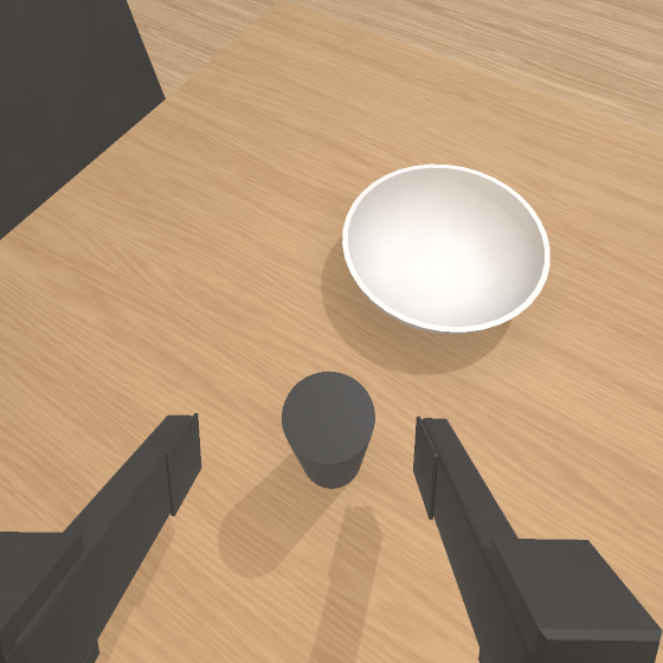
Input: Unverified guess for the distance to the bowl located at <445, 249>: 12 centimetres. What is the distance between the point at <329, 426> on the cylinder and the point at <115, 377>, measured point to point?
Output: 15.5 centimetres
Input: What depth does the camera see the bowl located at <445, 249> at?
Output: 26.5 centimetres
